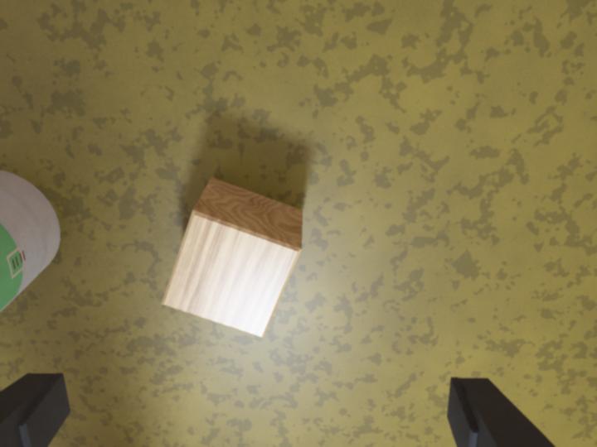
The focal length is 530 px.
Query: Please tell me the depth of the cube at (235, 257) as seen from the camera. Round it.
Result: Approx. 22 cm.
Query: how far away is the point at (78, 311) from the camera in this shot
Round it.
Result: Approx. 29 cm.
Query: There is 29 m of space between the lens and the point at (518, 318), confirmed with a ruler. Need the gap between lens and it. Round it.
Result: It looks closer to 29 cm, so I'd double-check that 29 m.
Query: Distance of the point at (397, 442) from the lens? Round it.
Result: Approx. 32 cm.
